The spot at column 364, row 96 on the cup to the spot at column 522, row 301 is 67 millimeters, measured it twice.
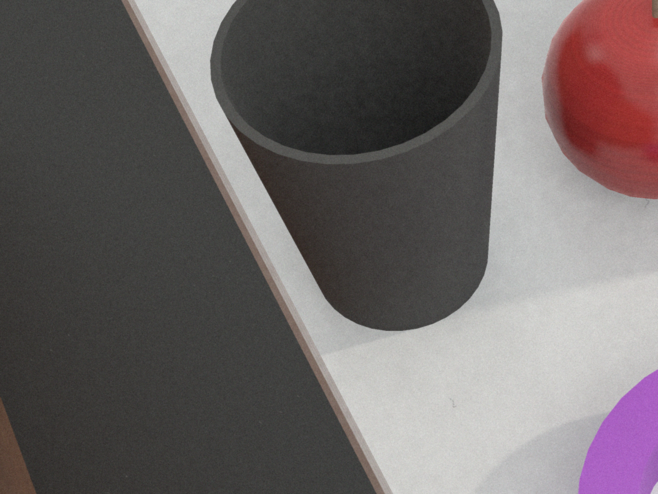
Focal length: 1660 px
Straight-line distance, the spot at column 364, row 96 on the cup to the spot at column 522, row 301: 67 millimeters.
